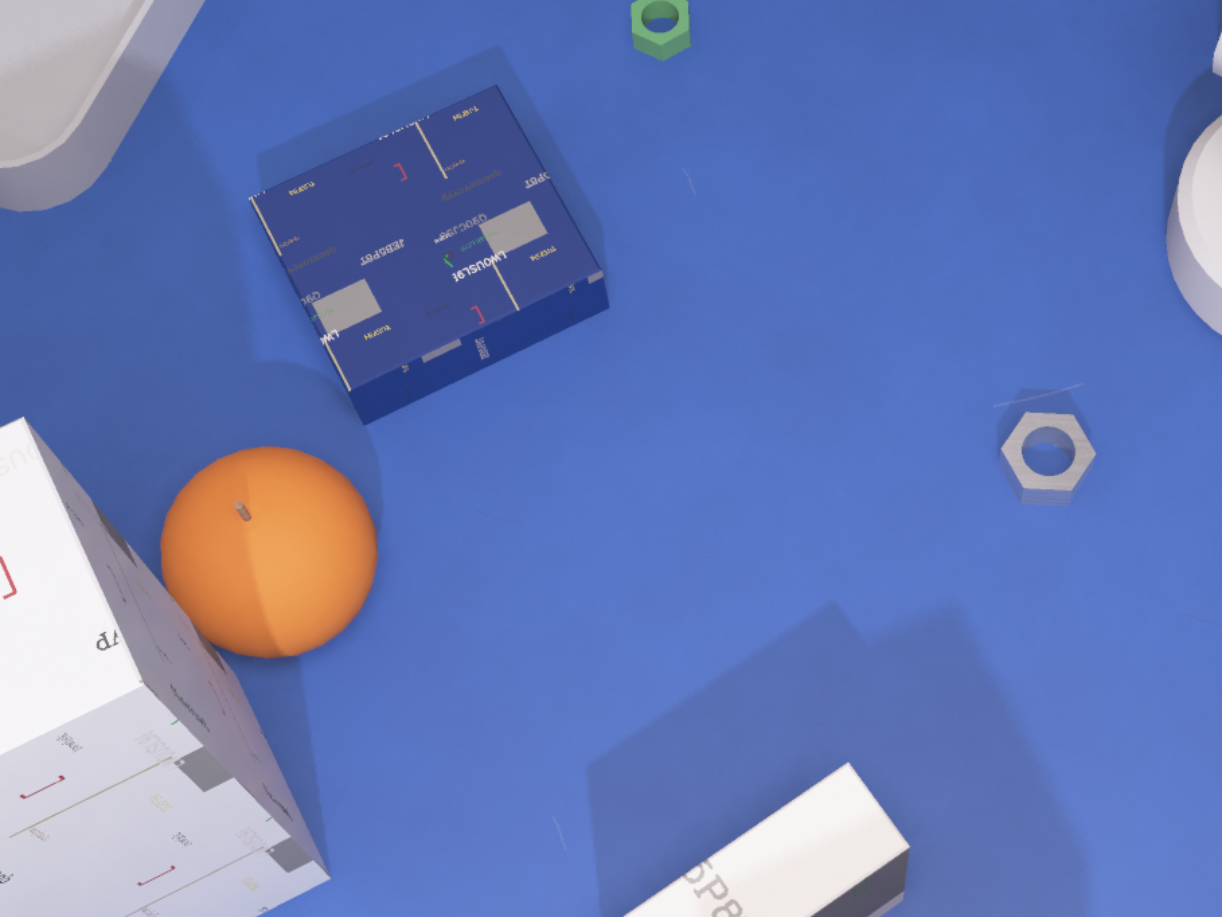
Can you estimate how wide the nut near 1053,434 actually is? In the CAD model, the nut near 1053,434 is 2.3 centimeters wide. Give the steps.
Actual size: about 2.3 cm (as stated)
There's nothing to calculate: the width is 2.3 cm.
